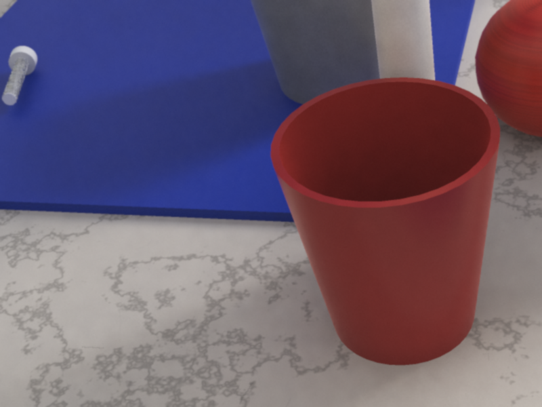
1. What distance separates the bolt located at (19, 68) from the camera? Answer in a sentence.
The camera is separated from the bolt located at (19, 68) by 57 cm.
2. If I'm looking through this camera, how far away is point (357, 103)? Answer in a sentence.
Point (357, 103) sits 37 cm from the camera.
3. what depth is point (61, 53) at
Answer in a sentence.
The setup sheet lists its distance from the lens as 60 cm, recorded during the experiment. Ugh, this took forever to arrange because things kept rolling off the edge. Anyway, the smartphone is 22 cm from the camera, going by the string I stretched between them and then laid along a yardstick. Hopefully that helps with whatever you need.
Point (61, 53) is at a depth of 60 cm.
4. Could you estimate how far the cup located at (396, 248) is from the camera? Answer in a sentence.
The camera depth at the cup located at (396, 248) is 32.2 cm.
